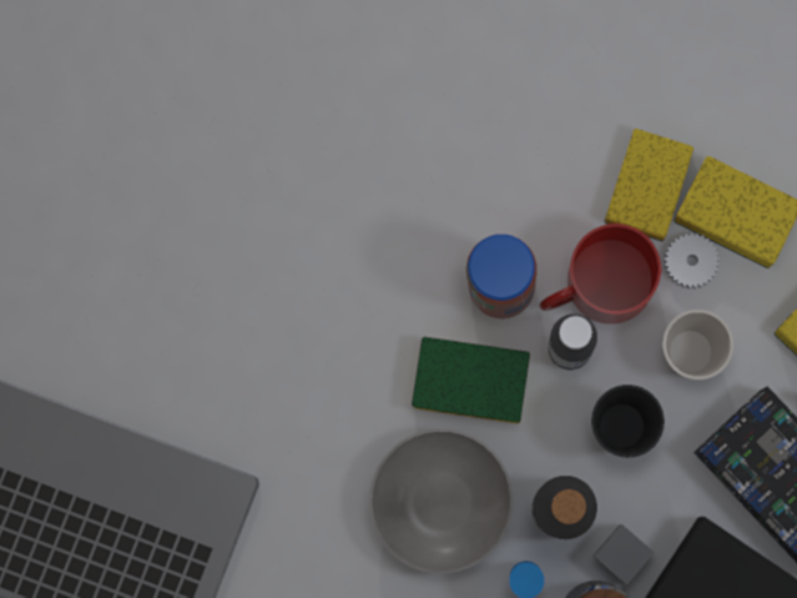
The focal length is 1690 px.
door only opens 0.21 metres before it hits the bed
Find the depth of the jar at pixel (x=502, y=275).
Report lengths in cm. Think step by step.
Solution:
Real size ≈ 6.5 cm
Edges: (467, 275), (535, 275)
Apparent size = 535 - 467 = 68 px
Depth = focal length × real size / apparent size = 1690 × 6.5 / 68 = 161.5 cm
